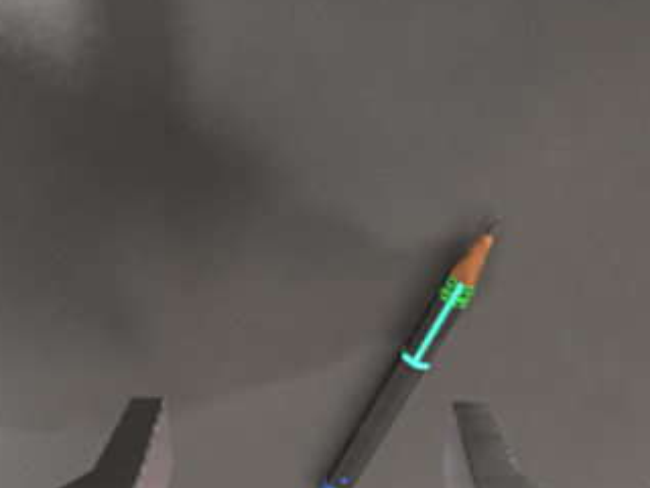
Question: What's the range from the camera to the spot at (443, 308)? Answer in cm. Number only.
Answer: 15.5

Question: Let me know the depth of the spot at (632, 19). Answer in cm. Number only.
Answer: 13.9

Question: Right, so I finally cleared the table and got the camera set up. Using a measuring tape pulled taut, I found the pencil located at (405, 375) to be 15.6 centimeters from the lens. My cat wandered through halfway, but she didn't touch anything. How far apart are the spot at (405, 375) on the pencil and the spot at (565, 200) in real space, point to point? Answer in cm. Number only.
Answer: 5.8

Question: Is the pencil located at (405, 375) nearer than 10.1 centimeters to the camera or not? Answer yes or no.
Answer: No

